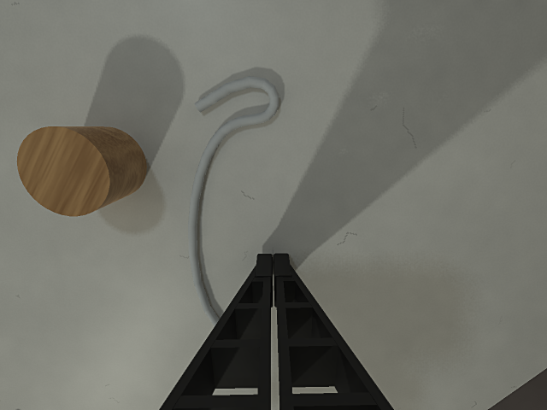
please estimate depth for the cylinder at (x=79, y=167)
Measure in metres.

0.103 meters

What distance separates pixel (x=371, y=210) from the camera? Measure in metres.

0.141 meters

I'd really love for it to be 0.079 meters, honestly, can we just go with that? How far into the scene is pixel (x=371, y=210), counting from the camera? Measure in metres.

0.141 meters

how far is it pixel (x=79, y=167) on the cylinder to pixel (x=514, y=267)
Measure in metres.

0.227 meters

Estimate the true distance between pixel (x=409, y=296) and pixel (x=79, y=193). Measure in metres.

0.18 meters

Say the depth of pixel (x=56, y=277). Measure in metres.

0.154 meters

